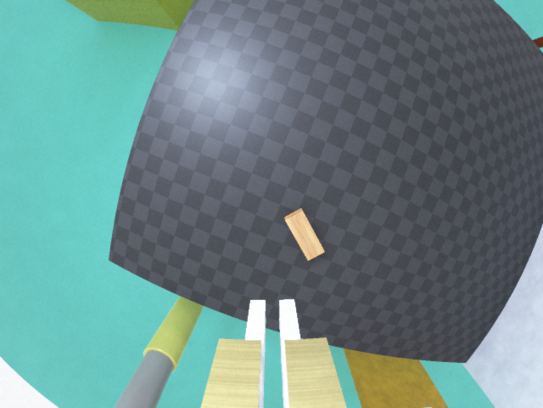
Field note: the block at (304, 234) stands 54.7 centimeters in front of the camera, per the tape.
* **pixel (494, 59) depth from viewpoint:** 46.9 centimeters
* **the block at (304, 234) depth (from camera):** 54.7 centimeters
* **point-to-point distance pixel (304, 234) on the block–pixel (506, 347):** 92.8 centimeters
